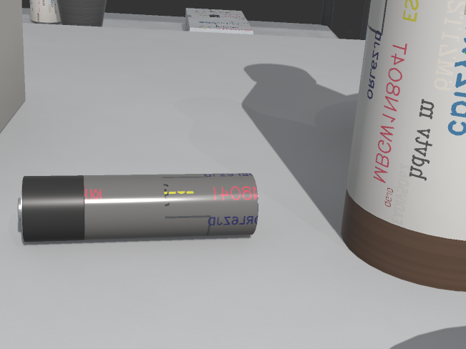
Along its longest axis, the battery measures 0.065 m.
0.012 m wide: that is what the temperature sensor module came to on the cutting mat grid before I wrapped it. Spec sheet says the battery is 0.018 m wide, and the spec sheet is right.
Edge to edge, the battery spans 0.018 m.
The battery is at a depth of 0.207 m.
